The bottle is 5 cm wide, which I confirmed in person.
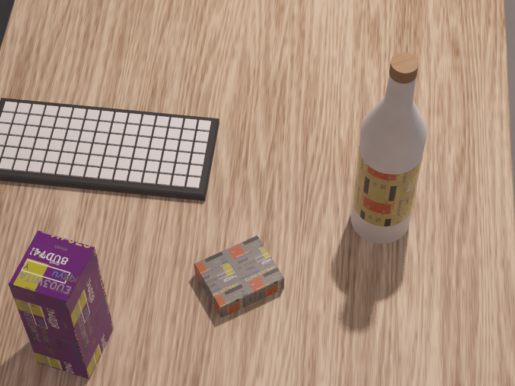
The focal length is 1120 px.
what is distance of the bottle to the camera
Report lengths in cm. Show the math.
Actual size = 5.0 cm (your figure)
Endpoints: (359, 142), (422, 152)
Apparent size = sqrt((422 - 359)^2 + (152 - 142)^2) = 64 px
Depth = focal length * actual size / apparent size = 1120 * 5.0 / 64 = 87.5 cm
